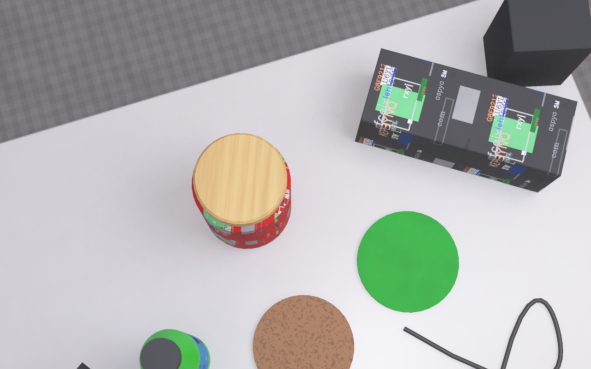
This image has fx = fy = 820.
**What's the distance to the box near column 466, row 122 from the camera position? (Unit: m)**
approx. 0.744 meters

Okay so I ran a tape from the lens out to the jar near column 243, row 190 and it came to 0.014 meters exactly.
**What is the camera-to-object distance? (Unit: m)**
I think there's been a mix-up: it looks like 0.677 meters, not 0.014 meters.

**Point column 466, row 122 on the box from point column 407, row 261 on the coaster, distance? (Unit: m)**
approx. 0.145 meters

